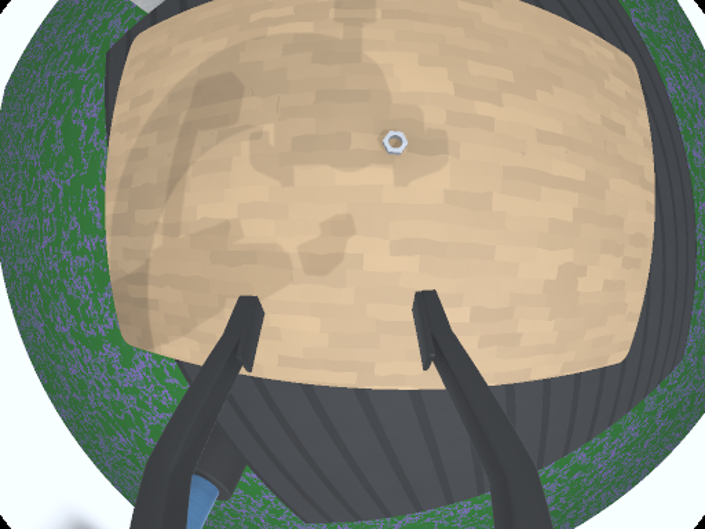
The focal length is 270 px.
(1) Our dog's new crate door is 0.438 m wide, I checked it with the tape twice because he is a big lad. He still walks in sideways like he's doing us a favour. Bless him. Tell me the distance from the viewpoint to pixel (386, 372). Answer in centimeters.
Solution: The depth is 22.1cm.
